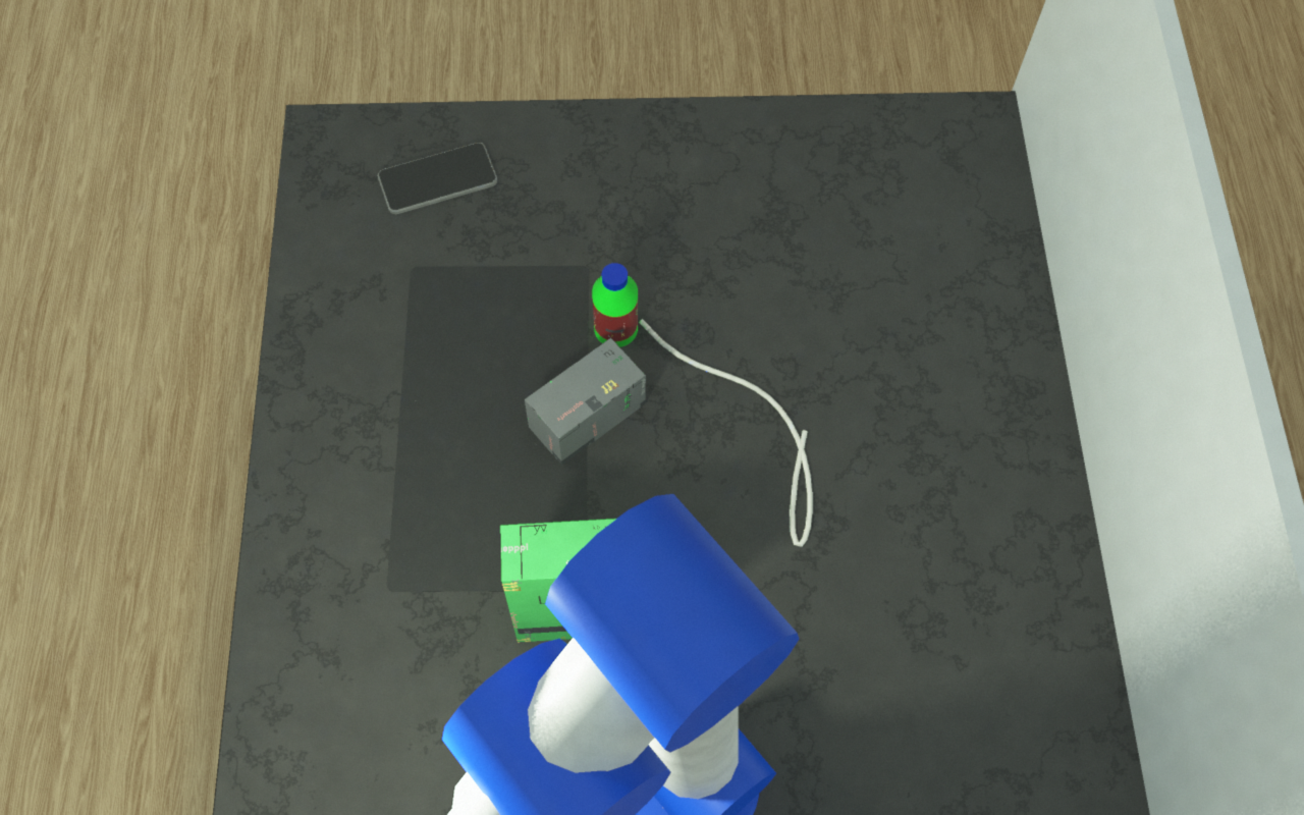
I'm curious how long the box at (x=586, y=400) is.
0.14 meters
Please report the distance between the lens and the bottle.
1.63 meters
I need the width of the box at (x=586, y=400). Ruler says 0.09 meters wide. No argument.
0.09 meters
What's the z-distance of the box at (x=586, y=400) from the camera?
1.63 meters
